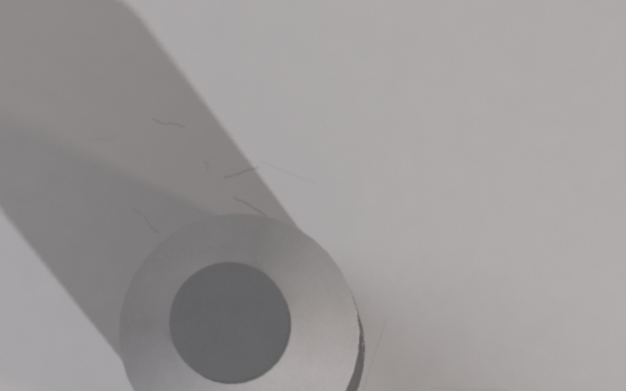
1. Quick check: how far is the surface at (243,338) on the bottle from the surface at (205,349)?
approximately 1 cm
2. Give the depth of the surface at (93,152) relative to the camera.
approximately 104.4 cm
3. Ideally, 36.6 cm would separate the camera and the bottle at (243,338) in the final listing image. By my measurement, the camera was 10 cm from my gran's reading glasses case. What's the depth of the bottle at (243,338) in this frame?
approximately 89.9 cm
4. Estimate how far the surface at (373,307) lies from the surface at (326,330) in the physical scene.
approximately 10.9 cm
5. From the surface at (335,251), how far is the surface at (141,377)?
approximately 11.9 cm
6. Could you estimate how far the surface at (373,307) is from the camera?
approximately 103.7 cm
